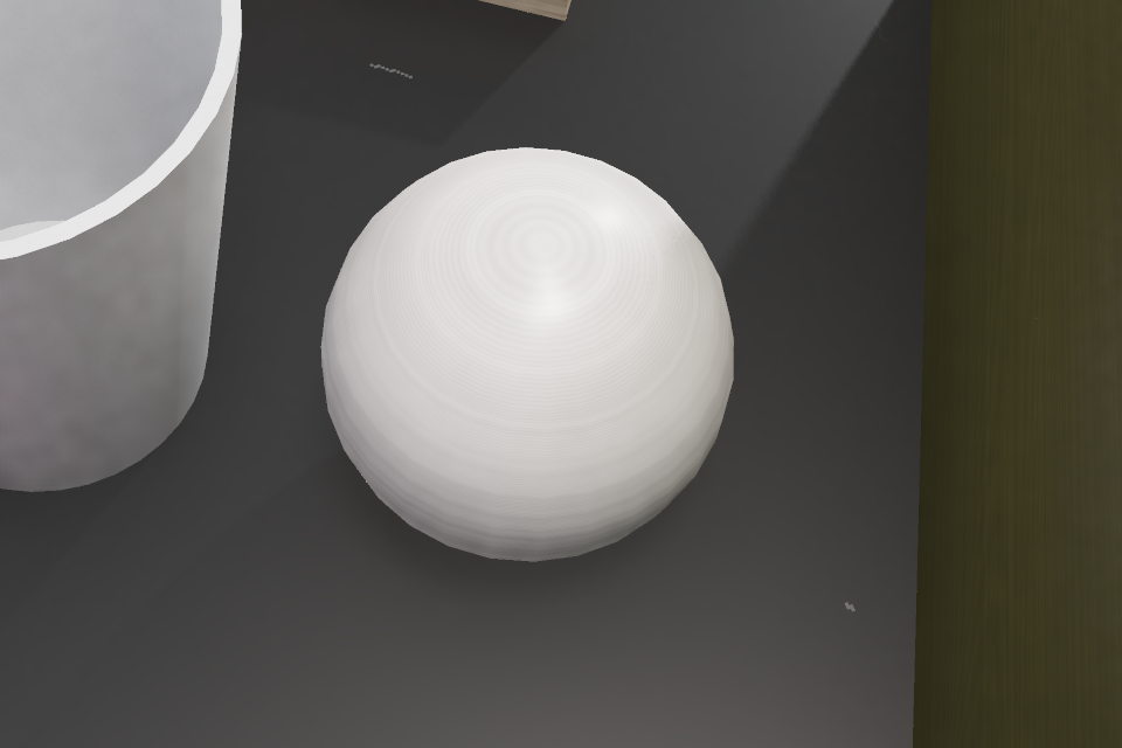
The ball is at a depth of 32 cm.
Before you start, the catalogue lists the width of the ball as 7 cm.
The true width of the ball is 7 cm.
